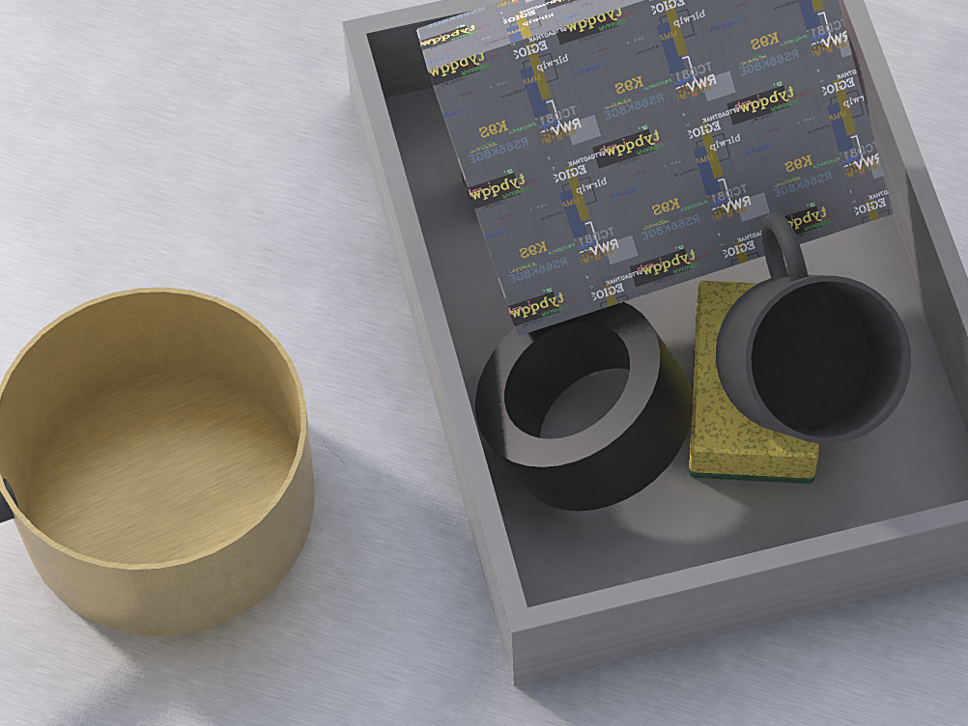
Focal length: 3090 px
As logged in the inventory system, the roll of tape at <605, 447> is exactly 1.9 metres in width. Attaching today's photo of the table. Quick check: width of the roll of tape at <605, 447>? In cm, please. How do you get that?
1.9 metres can't be right, so I'll go by the picture.
Depth ≈ 168.8 cm
Edges: (504, 463), (664, 344)
Size in the image = sqrt((664 - 504)^2 + (463 - 344)^2) = 199 px
True size = depth * size in the image / focal length = 168.8 * 199 / 3090 = 10.9 cm
